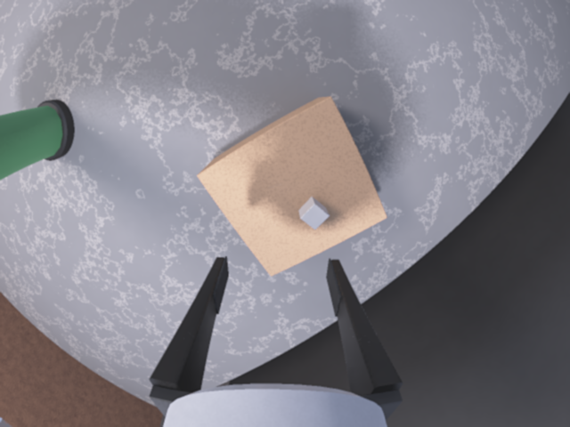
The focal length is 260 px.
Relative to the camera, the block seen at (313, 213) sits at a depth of 23.6 cm.
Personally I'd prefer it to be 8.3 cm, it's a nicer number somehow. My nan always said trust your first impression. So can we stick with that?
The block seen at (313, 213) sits 23.6 cm from the camera.
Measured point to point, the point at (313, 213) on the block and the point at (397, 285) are 59.1 cm apart.
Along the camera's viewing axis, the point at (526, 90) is 25.8 cm out.
